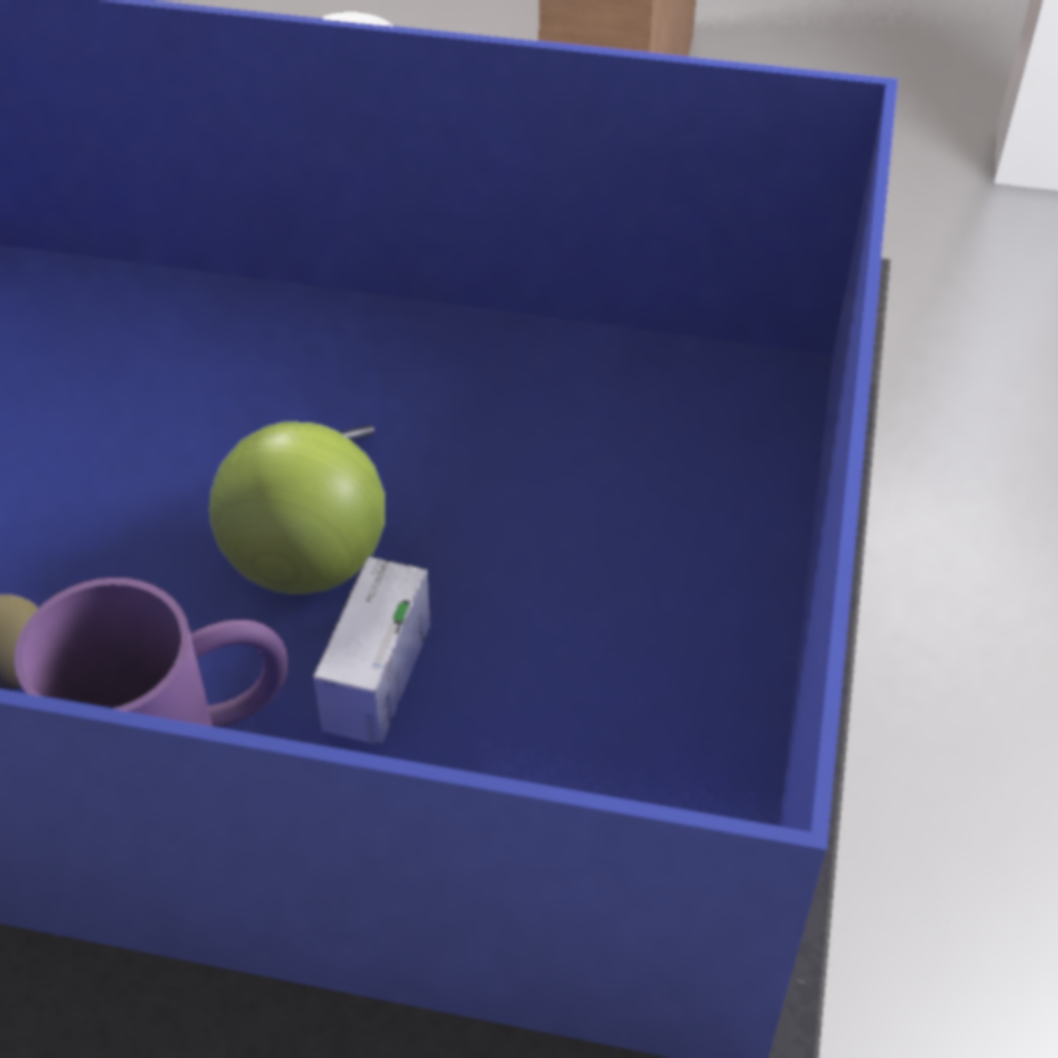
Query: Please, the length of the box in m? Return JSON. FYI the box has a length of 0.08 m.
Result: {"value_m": 0.08}
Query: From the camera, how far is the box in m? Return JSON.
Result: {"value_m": 0.72}
